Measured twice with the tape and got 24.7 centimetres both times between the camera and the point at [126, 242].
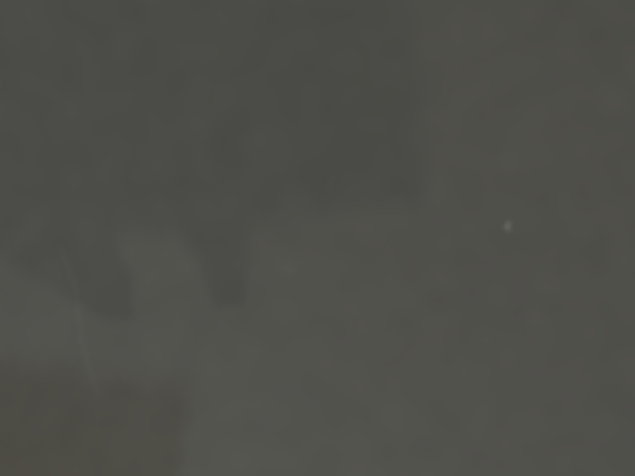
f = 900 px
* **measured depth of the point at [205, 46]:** 26.8 centimetres.
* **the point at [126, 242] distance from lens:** 24.7 centimetres.
